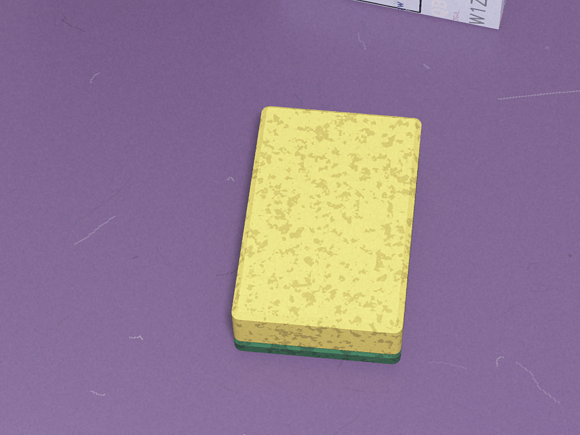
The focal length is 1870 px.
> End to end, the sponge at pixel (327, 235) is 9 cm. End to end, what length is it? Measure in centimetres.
9 cm
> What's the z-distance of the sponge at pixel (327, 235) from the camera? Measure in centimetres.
64 cm
